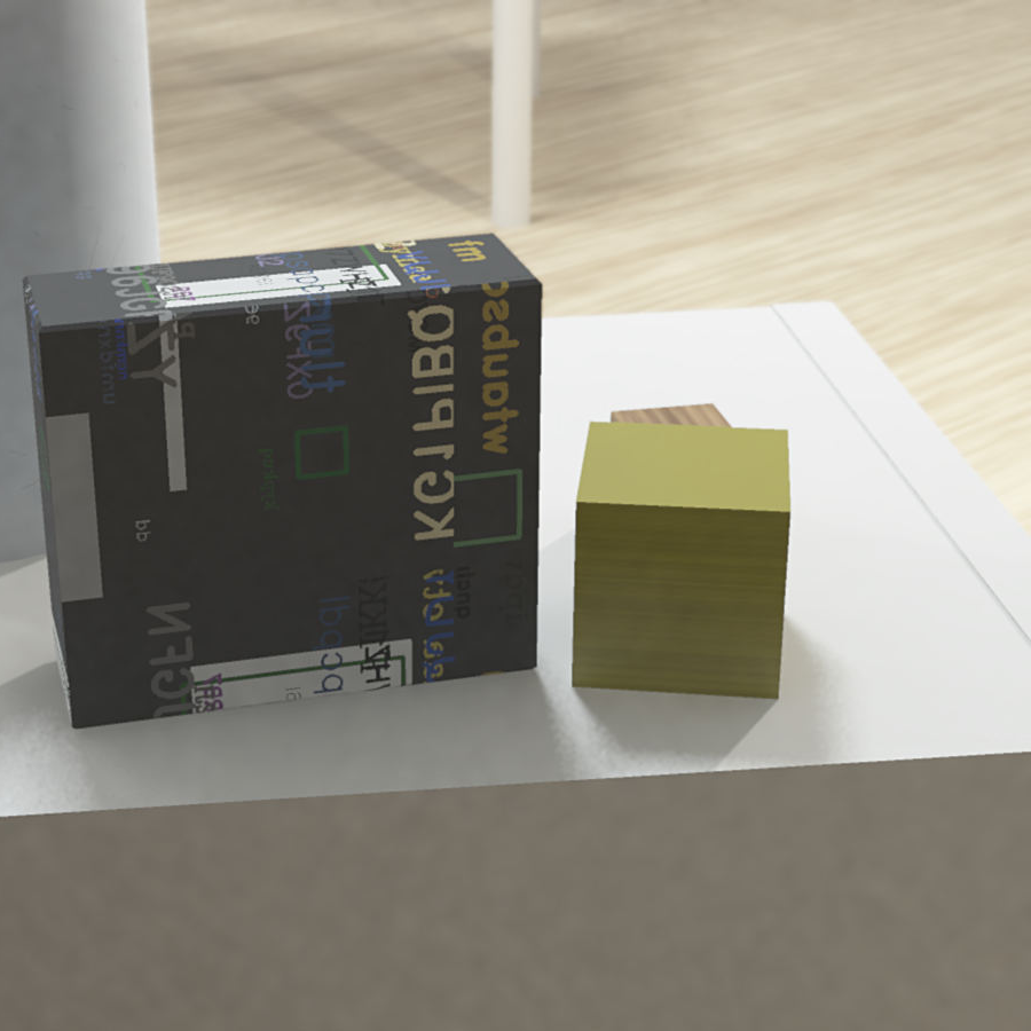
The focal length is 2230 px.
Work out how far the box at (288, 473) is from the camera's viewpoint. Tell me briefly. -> 381 millimeters or so.
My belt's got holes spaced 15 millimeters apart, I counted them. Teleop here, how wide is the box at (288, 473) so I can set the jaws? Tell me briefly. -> 87 millimeters or so.
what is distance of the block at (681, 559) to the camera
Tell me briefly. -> Depth: 389 millimeters.
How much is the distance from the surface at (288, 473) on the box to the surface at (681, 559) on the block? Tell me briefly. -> Roughly 70 millimeters.
